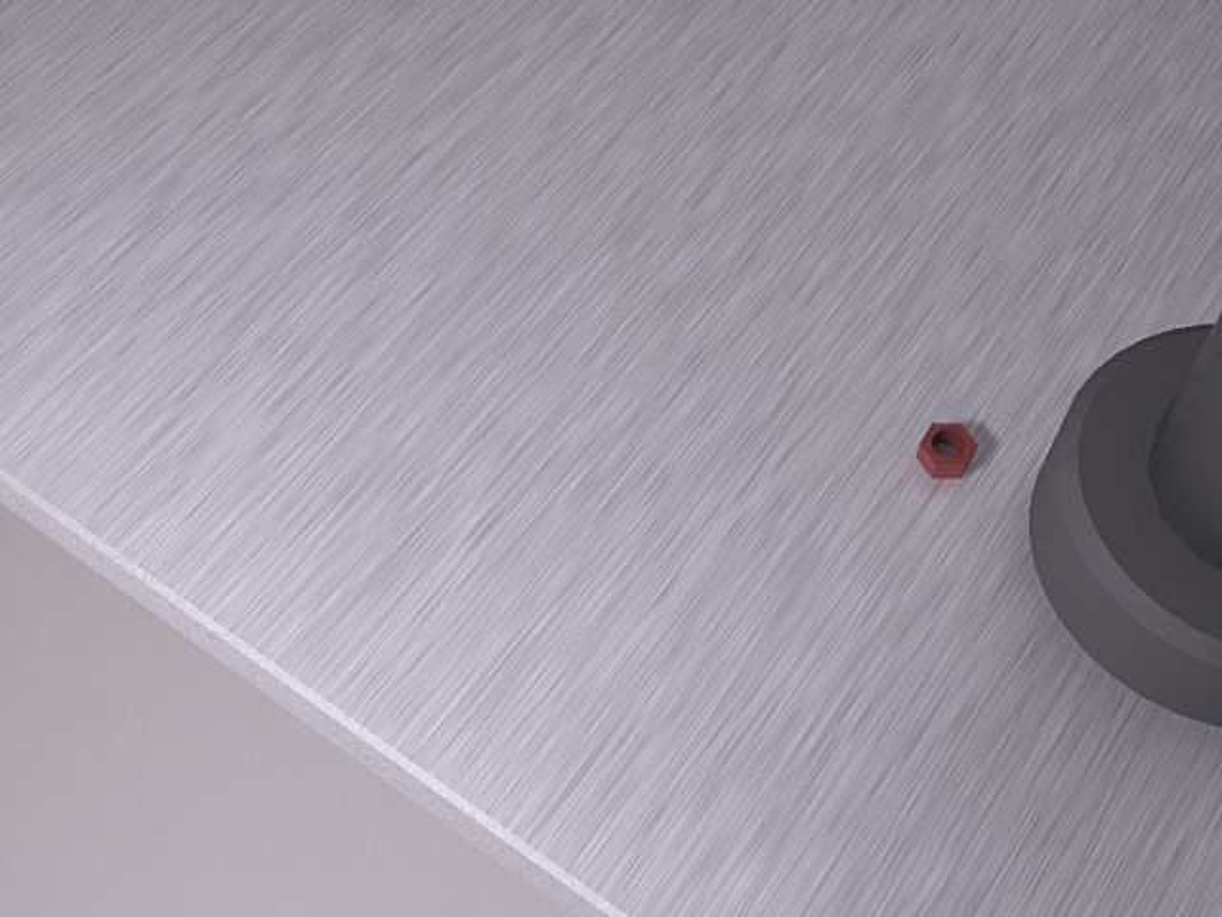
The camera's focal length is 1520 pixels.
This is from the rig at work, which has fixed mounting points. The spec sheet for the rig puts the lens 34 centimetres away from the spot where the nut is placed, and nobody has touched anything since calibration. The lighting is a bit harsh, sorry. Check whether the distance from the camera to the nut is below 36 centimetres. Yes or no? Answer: Yes.
